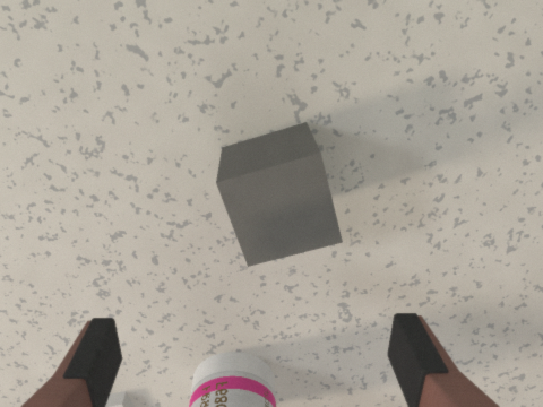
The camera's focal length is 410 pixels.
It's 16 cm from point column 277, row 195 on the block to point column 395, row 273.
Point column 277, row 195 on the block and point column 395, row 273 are 16 cm apart.
